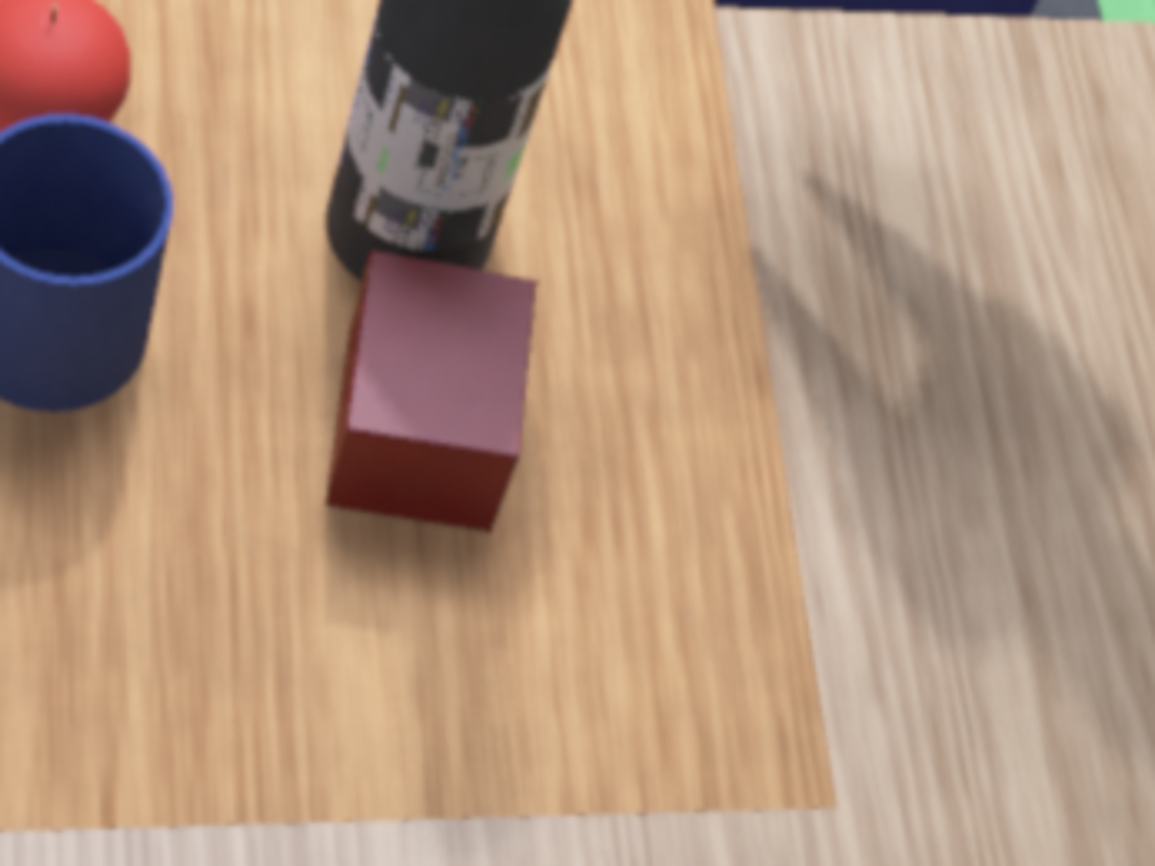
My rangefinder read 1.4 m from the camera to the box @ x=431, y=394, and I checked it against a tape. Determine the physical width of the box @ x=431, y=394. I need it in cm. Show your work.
Distance: about 140.0 cm (given)
Edge pixels: (344, 378), (525, 407)
Apparent span = sqrt((525 - 344)^2 + (407 - 378)^2) = 183 px
Focal length: about 3380 px
True span = distance * apparent span / focal length = 140.0 * 183 / 3380 = 7.6 cm
